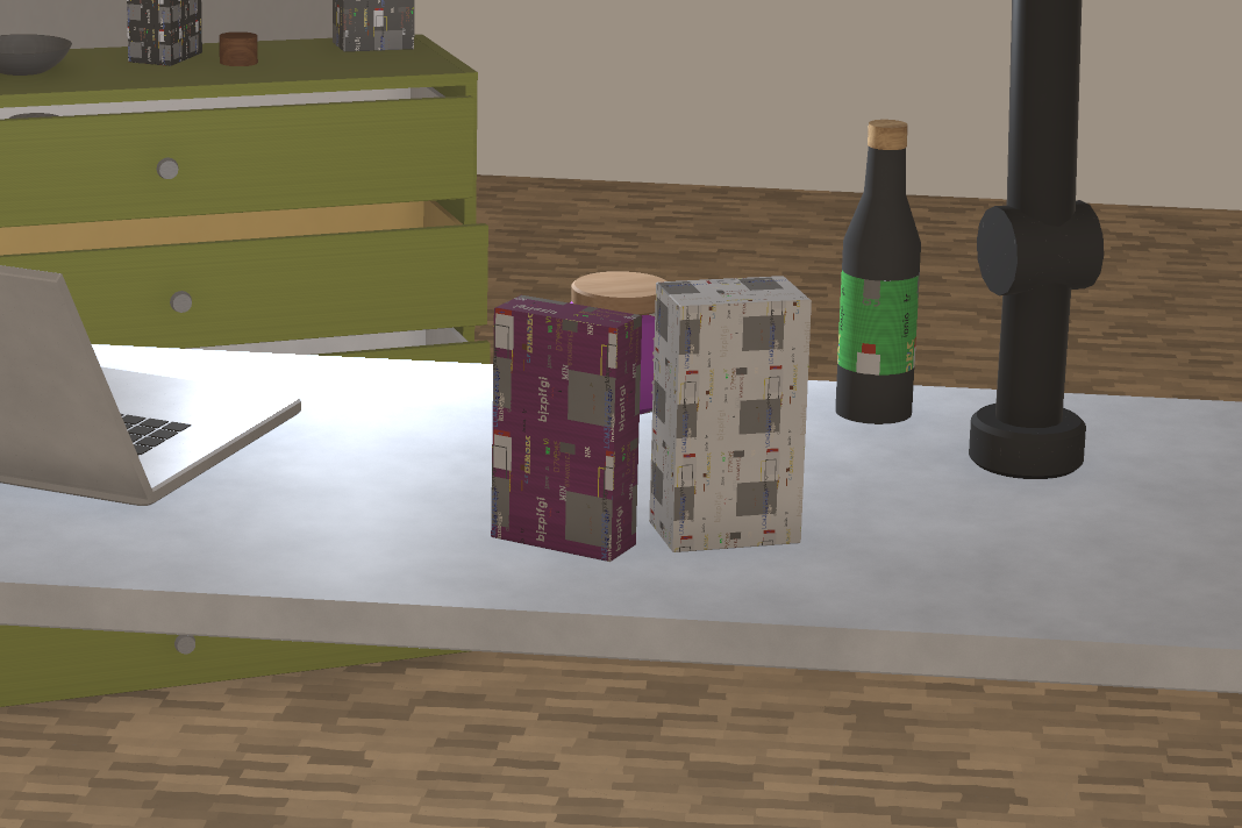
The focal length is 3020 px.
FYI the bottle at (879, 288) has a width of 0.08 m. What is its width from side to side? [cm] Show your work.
Real span ≈ 8.0 cm (given)
No estimate is needed, so the answer is 8.0 cm.
